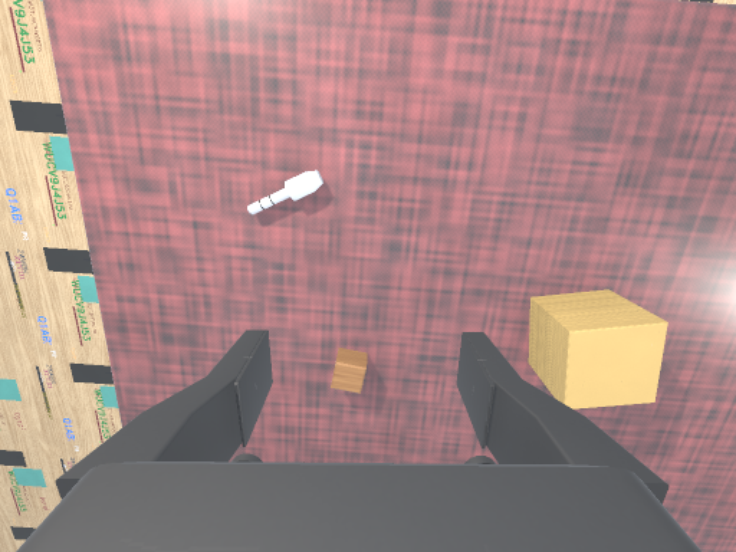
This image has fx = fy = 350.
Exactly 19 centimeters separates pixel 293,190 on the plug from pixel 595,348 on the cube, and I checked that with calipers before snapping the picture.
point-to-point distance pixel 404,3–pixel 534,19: 7 centimeters.
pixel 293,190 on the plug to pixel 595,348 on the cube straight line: 19 centimeters.
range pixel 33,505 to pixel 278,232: 179 centimeters.
